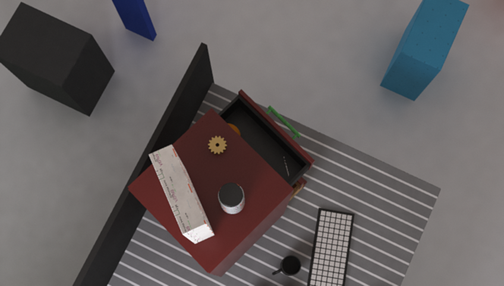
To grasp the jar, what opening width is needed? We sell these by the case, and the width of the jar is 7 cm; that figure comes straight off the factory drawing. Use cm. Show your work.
True span = 7.0 cm (your figure)
So the width is 7.0 cm.
